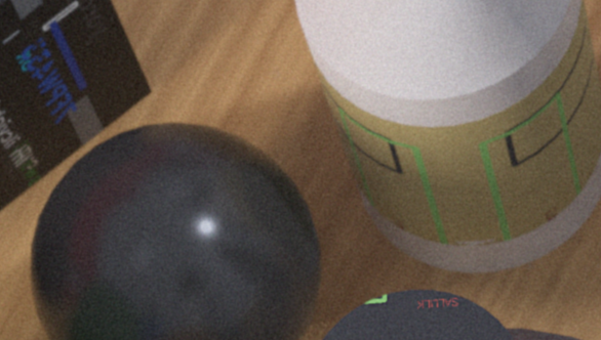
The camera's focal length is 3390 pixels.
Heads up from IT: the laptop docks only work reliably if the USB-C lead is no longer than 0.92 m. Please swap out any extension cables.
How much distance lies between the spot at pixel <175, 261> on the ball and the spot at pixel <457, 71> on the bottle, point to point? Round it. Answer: Approximately 0.08 m.
